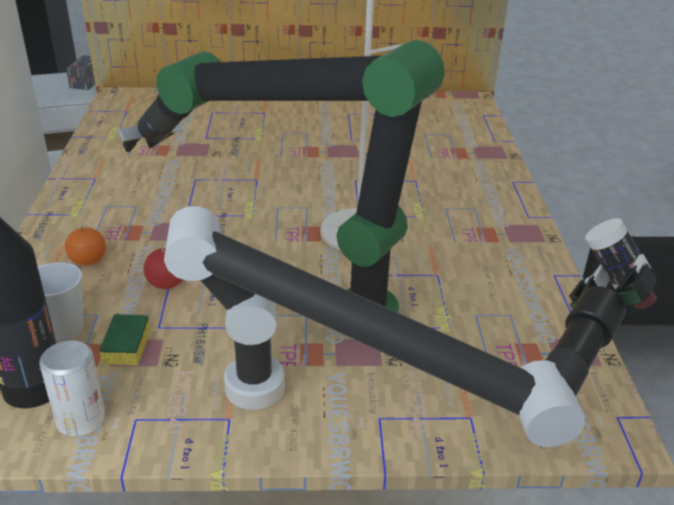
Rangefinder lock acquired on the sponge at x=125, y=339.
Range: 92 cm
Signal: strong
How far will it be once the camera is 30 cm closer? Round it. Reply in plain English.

Going by the figure you gave, it's 62 cm.

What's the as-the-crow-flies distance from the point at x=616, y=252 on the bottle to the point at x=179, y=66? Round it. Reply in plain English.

I get 56 cm.

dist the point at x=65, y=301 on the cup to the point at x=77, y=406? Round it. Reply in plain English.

16 cm

